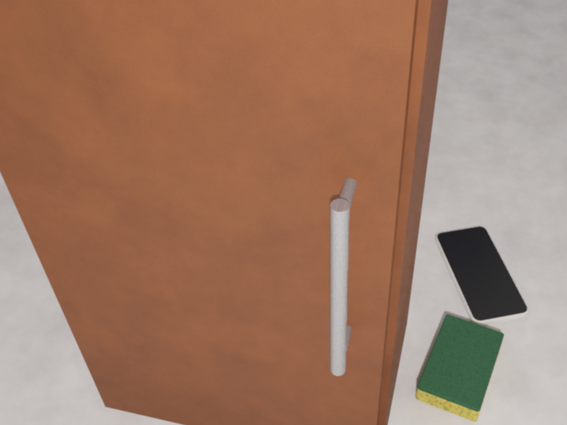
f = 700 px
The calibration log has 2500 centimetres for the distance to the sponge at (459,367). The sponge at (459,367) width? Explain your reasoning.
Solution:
2500 centimetres can't be right, so I'll go by the picture.
Depth ~ 72.6 cm
Edge pixels: (429, 357), (490, 377)
Apparent size = sqrt((490 - 429)**2 + (377 - 357)**2) = 64 px
Real size = depth * apparent size / focal length = 72.6 * 64 / 700 = 6.6 cm
